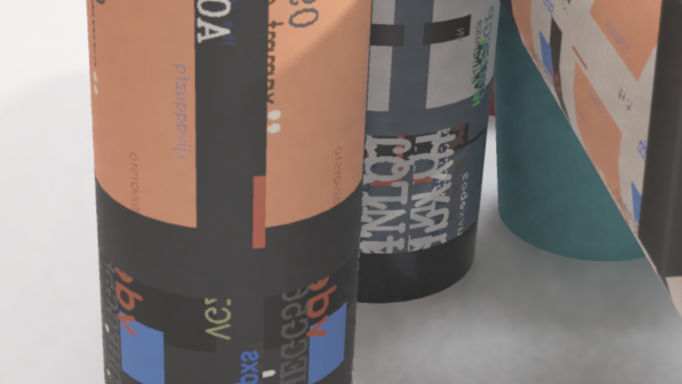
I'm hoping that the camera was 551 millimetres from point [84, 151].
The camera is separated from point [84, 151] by 430 millimetres.
